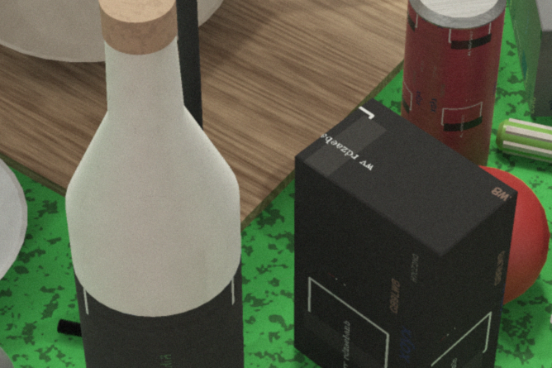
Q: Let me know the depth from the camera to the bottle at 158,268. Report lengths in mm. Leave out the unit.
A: 773
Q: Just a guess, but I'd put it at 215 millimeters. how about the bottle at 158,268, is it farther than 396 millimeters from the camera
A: yes
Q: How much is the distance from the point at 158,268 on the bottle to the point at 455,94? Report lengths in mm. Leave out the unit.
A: 277
